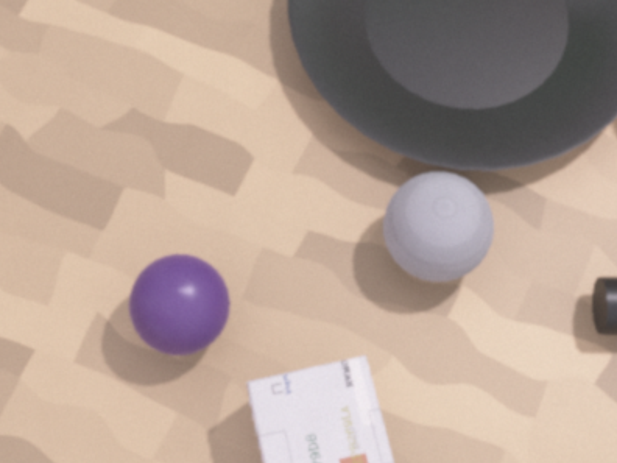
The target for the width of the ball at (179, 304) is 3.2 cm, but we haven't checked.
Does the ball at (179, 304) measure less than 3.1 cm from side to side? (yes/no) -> no
